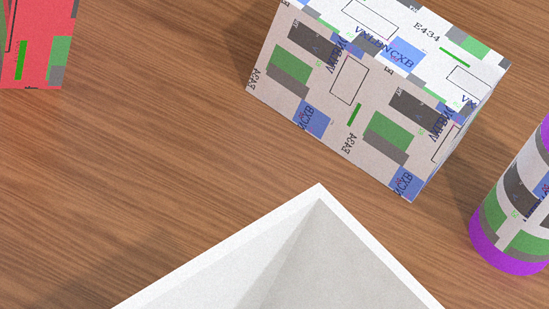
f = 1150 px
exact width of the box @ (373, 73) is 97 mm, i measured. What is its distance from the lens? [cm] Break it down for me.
Real span ≈ 9.7 cm (your figure)
Opposite edges: (277, 10), (464, 134)
Span in pixels = √((464 − 277)² + (134 − 10)²) = 224 px
Depth = focal length × real span ÷ span in pixels = 1150 × 9.7 ÷ 224 = 49.8 cm
